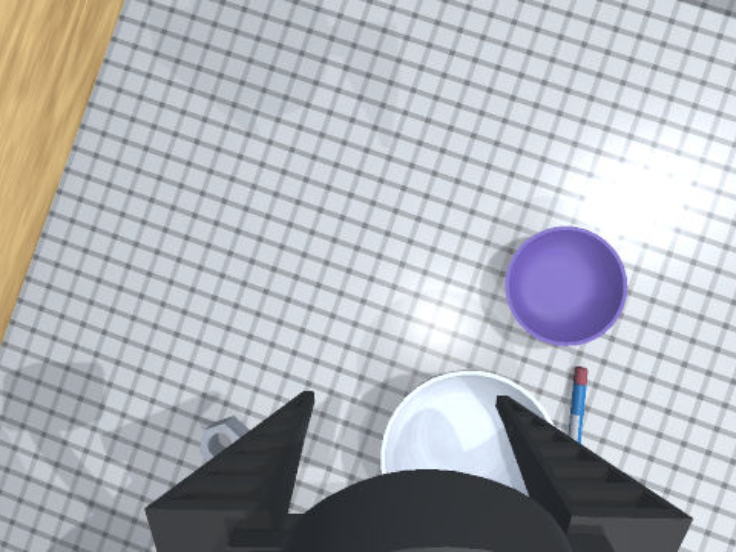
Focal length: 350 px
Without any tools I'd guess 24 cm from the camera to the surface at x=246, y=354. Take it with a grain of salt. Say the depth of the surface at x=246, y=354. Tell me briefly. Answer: The surface at x=246, y=354 sits 30.8 cm from the camera.
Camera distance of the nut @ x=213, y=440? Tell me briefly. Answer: The depth of the nut @ x=213, y=440 is 30.1 cm.
